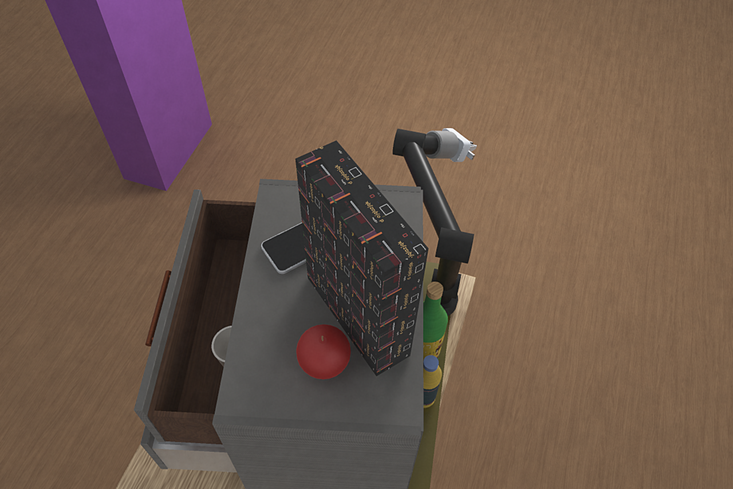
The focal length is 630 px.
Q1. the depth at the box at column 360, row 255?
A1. 0.73m

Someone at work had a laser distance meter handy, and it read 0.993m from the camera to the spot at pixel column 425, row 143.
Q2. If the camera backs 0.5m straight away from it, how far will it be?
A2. 1.493m

